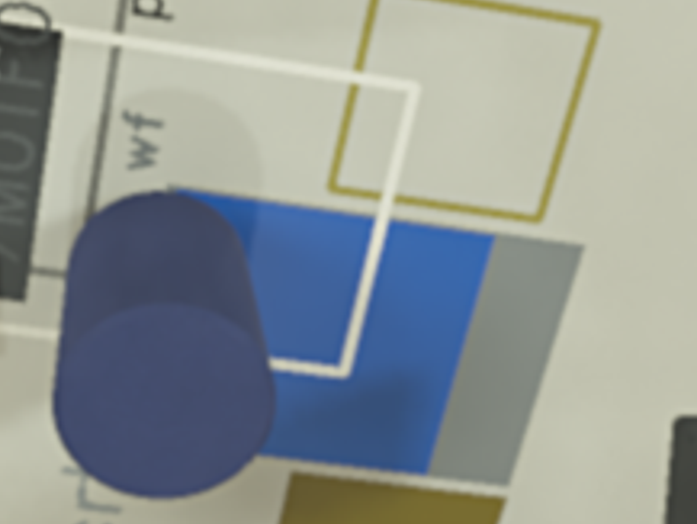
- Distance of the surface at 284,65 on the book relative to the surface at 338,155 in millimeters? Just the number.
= 16
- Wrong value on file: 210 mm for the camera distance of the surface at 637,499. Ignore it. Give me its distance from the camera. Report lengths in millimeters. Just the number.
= 209
